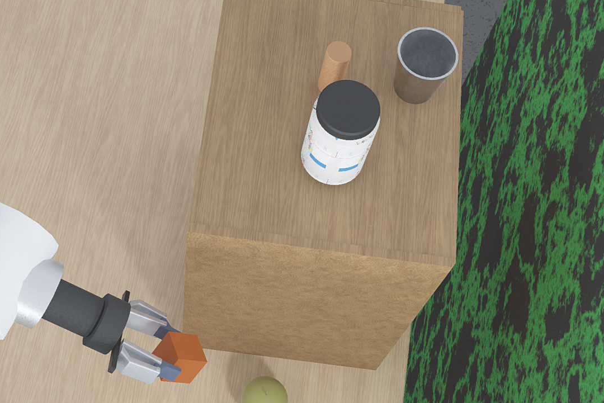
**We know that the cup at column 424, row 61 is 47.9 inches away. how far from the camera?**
Using the given value, 47.9 inches.

